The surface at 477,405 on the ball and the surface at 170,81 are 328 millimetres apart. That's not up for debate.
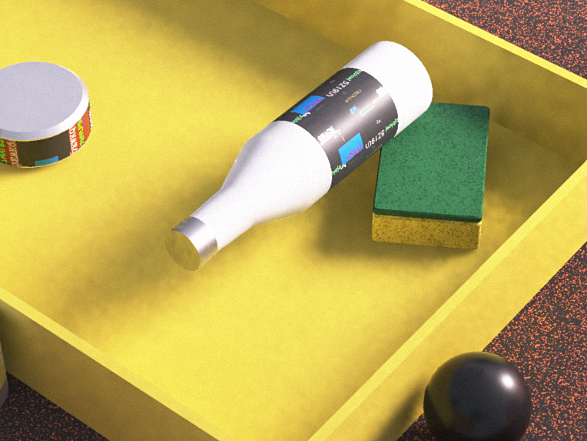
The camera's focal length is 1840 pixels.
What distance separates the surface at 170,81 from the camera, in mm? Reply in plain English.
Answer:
Depth: 1098 millimetres.
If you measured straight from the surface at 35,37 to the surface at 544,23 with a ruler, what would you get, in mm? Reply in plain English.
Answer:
313 millimetres
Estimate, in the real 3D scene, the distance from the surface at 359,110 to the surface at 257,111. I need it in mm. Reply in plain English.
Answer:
It comes to 121 millimetres.
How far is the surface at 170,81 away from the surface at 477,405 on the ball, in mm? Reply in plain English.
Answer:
According to the information above, 328 millimetres.
